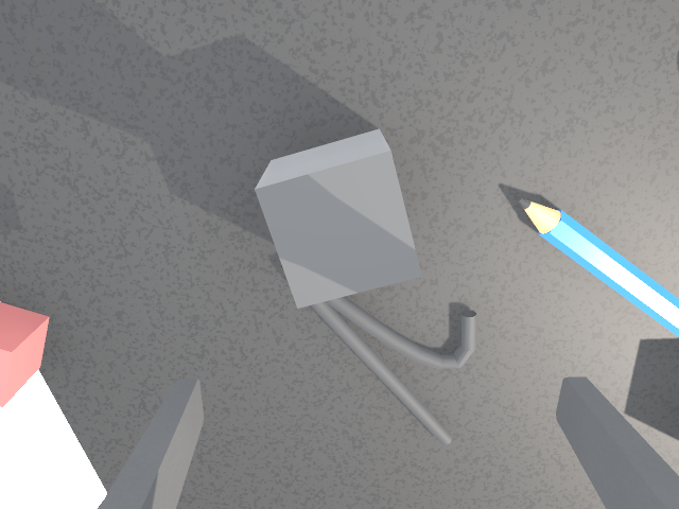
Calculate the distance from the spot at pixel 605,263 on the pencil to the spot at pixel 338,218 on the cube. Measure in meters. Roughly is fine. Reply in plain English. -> Between the spot at pixel 605,263 on the pencil and the spot at pixel 338,218 on the cube, the distance is 0.09 metres.
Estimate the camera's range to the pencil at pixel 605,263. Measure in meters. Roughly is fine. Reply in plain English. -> The camera sees the pencil at pixel 605,263 at a depth of 0.17 metres.
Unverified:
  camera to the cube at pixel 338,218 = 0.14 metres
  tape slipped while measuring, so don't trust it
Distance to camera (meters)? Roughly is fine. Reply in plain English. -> The distance between the lens and the cube at pixel 338,218 is 0.13 metres.
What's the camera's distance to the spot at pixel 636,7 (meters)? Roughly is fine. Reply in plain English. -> Measured from the camera, the spot at pixel 636,7 is 0.15 metres away.
